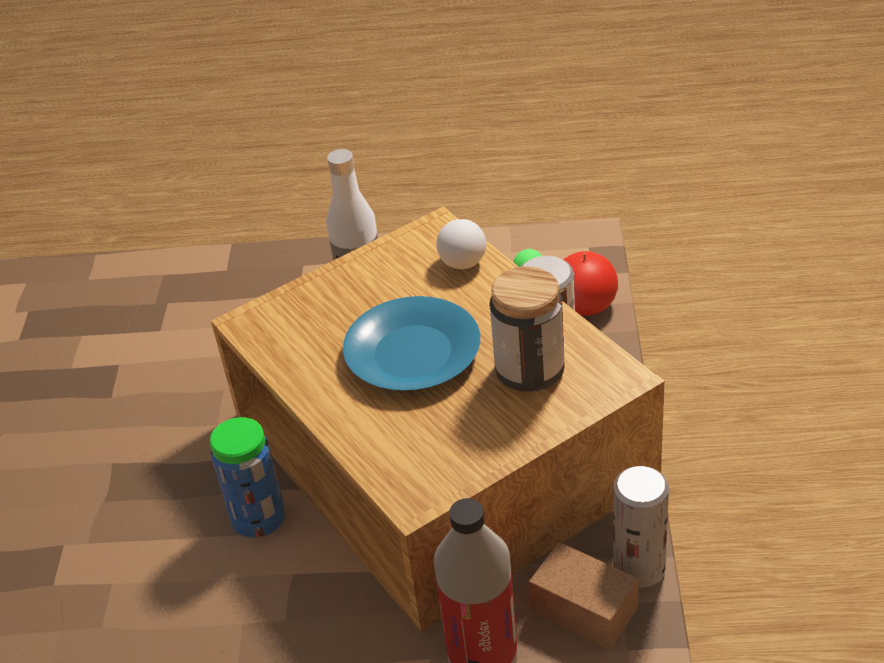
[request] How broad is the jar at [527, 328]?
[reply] Something like 6.9 centimetres.
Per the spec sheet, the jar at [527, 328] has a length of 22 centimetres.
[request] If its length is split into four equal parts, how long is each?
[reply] That would be 5.5 centimetres.
